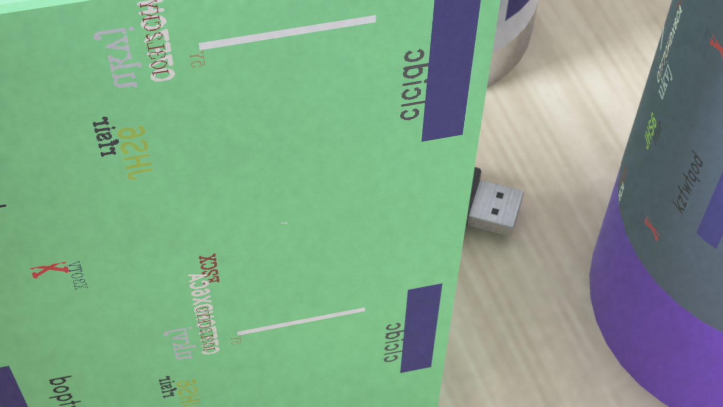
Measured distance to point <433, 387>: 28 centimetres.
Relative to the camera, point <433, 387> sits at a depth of 28 centimetres.
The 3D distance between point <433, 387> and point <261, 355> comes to 4.8 centimetres.
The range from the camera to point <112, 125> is 18.2 centimetres.
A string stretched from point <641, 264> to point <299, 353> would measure 7.9 centimetres.
